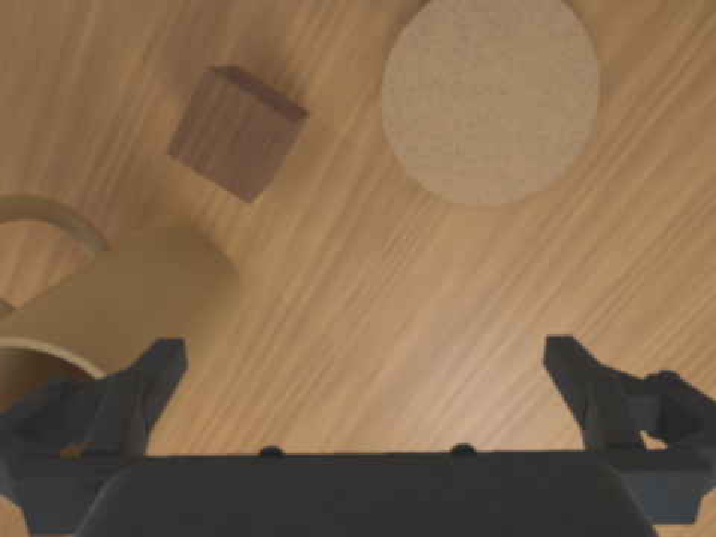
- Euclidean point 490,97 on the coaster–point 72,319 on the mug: 17.3 cm
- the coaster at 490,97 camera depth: 21.9 cm
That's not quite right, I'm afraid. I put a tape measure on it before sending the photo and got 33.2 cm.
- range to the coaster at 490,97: 33.2 cm
